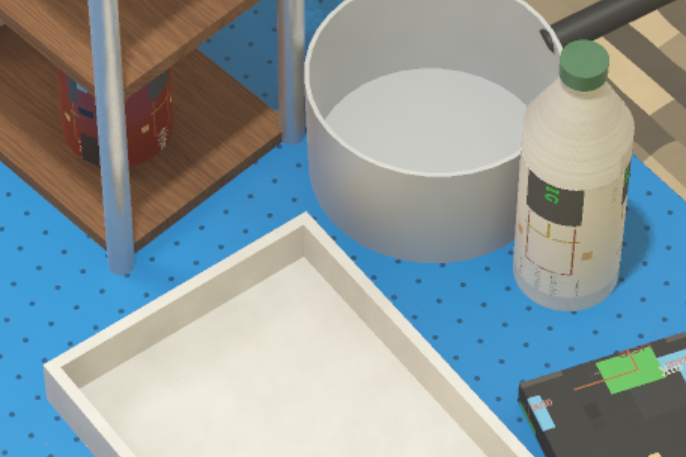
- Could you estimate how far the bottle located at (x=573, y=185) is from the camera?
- 2.27 meters
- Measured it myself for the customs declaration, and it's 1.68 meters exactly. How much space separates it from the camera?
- 1.68 meters
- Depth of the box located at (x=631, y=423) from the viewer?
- 1.7 meters
